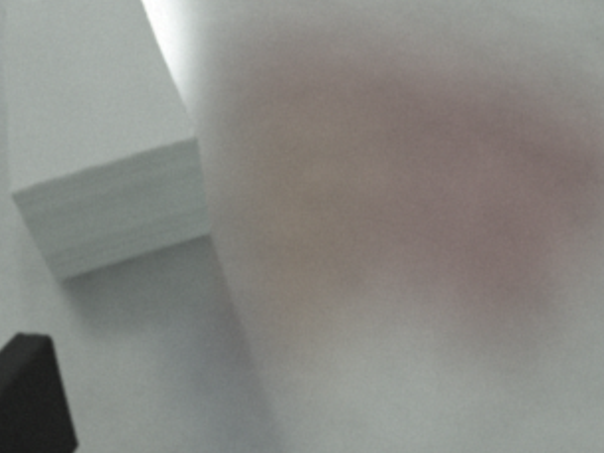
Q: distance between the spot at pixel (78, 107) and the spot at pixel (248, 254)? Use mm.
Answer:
97 millimetres
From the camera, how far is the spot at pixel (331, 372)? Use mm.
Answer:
229 millimetres
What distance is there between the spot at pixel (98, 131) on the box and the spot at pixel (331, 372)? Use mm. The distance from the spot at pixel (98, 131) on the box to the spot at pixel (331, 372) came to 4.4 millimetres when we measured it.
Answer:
Roughly 131 millimetres. The 4.4 millimetres figure must have the wrong number or unit.
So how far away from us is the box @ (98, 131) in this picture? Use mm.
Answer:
223 millimetres
